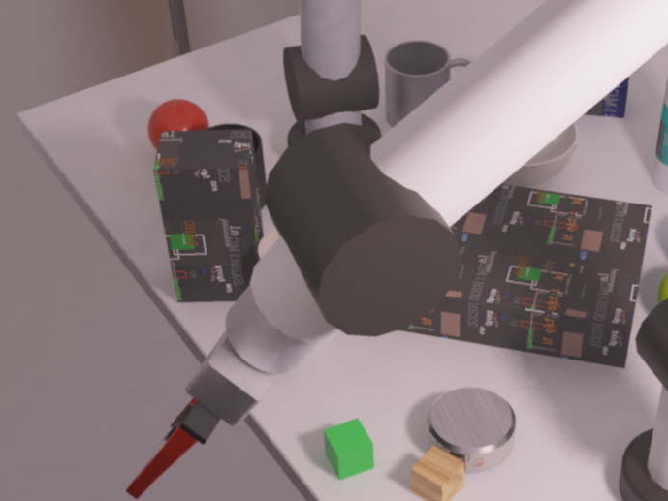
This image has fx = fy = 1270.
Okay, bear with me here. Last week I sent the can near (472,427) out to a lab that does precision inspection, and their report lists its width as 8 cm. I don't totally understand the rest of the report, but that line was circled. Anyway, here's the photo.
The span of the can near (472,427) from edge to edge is 8 cm.
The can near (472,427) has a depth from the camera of 115 cm.
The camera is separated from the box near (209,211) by 125 cm.
